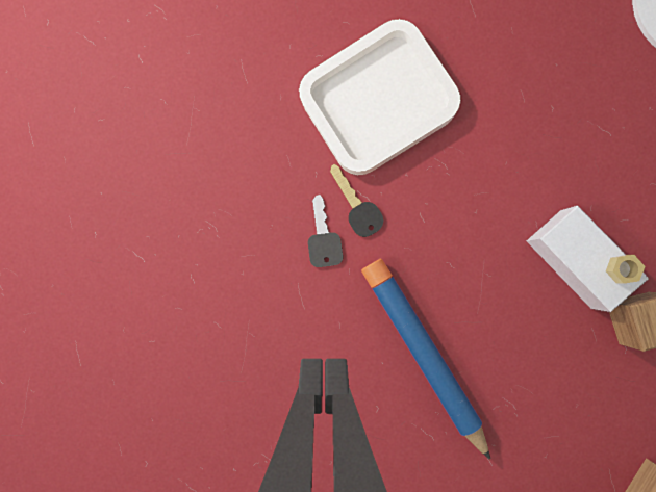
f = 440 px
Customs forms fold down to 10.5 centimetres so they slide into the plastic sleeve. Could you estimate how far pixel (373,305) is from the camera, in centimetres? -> 30.7cm
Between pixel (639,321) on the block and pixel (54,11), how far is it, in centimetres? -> 46.2cm
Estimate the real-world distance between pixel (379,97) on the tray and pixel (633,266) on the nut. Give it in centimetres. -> 19.4cm
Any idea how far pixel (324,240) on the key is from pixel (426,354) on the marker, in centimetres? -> 10.2cm
